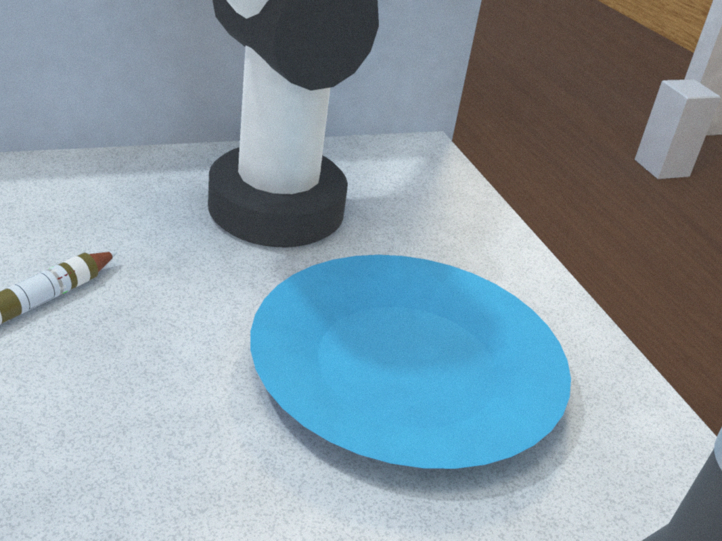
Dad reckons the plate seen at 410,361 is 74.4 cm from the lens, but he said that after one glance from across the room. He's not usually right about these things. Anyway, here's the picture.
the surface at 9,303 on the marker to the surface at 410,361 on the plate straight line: 24.9 cm
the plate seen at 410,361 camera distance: 55.6 cm
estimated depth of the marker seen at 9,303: 53.4 cm
